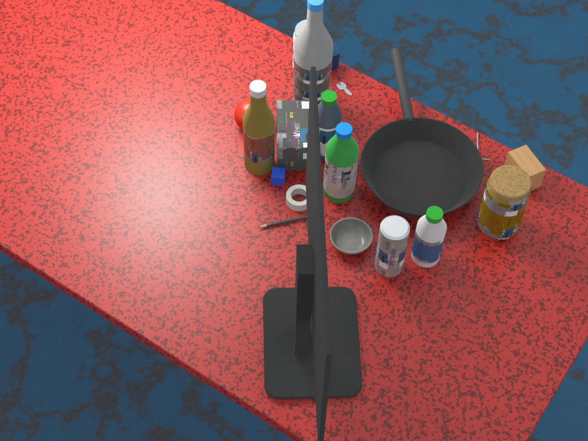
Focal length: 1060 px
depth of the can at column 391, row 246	6.2 feet
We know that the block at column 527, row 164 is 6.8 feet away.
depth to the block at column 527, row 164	6.8 feet
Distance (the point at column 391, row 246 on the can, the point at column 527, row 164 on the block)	1.2 feet
